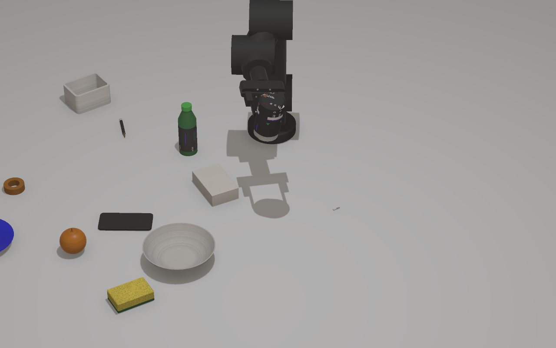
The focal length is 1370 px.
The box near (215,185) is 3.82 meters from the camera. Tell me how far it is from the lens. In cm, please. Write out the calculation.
Distance from the camera ≈ 382.0 cm (your figure)
No estimate is needed, so the answer is 382.0 cm.
